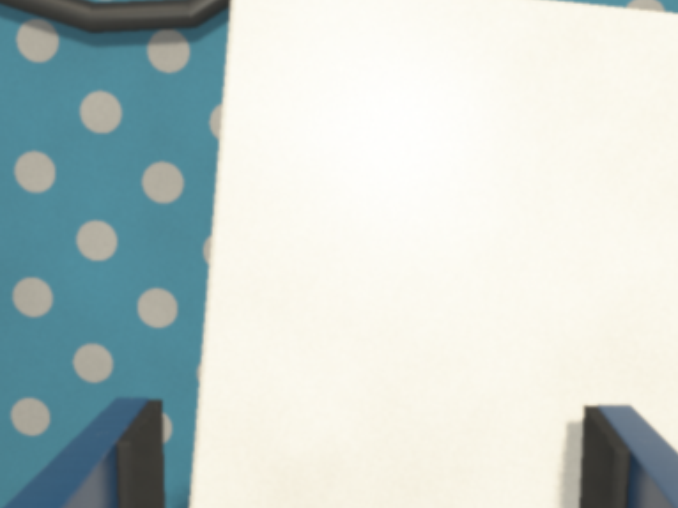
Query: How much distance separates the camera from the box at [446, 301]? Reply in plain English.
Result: Somewhere near 5 inches.
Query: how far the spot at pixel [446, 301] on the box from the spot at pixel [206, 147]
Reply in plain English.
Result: ~3.1 inches
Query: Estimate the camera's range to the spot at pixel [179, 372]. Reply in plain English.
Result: That's 7.7 inches.
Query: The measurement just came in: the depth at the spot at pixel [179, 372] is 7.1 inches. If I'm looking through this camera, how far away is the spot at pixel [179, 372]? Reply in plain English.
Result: 7.1 inches, going by the figure you gave.
